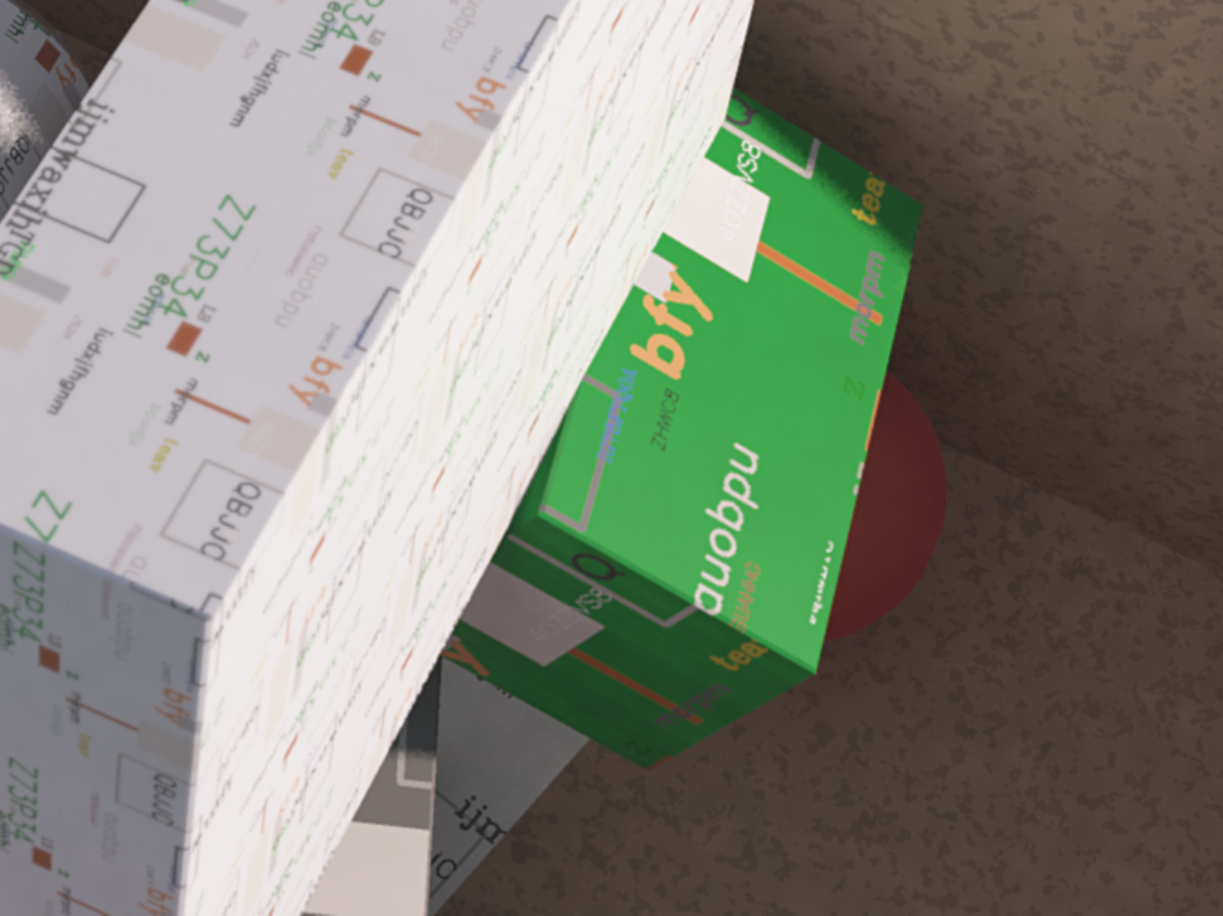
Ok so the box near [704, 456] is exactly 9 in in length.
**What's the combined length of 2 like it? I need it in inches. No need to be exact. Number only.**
18

